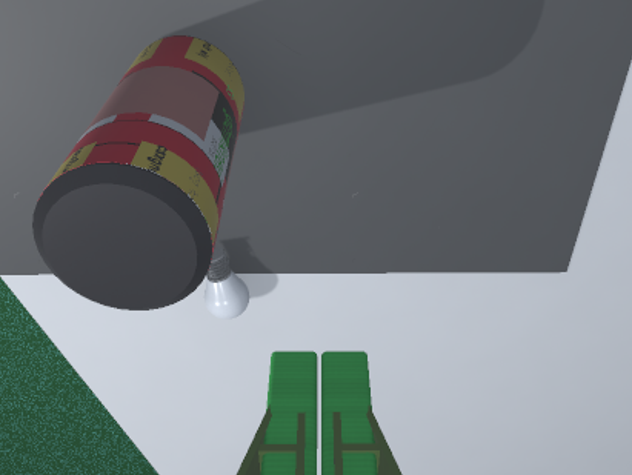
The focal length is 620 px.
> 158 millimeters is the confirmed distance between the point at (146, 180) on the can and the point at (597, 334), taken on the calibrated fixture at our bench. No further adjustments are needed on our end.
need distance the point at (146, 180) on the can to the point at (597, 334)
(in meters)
0.158 m
